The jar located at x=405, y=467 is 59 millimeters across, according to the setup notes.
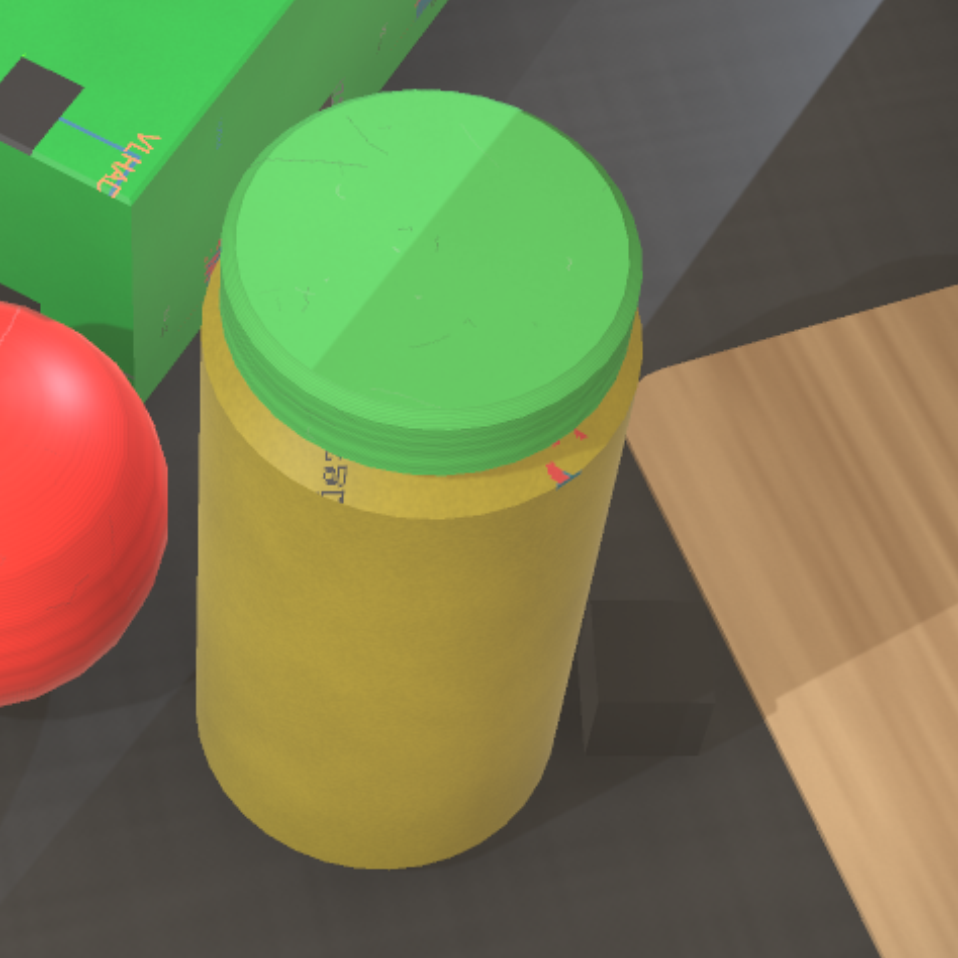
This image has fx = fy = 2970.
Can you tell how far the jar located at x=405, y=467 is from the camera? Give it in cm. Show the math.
True size ~ 5.9 cm, as given
Edge pixels: (198, 476), (613, 482)
Size in pixels = sqrt((613 - 198)**2 + (482 - 476)**2) = 415 px
Depth = focal length * true size / size in pixels = 2970 * 5.9 / 415 = 42.2 cm
